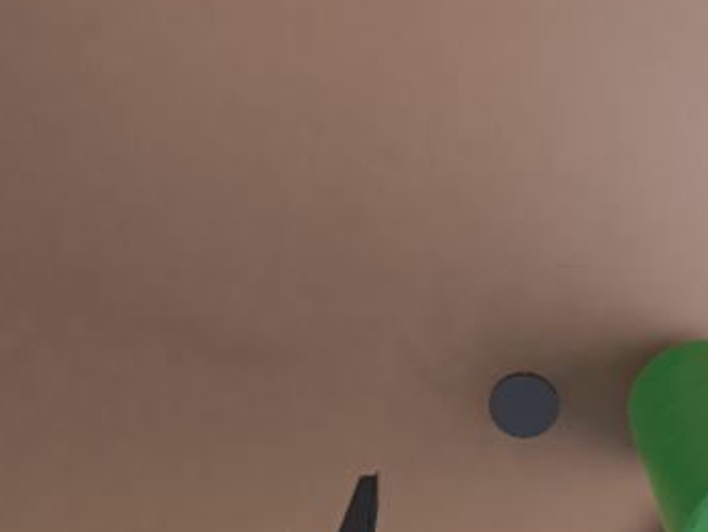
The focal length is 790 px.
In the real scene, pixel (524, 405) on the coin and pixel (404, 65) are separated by 0.095 m, point to point.
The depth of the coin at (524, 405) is 0.21 m.
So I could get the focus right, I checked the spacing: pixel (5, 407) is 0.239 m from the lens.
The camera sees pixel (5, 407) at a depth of 0.239 m.
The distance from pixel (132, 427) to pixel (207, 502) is 0.031 m.
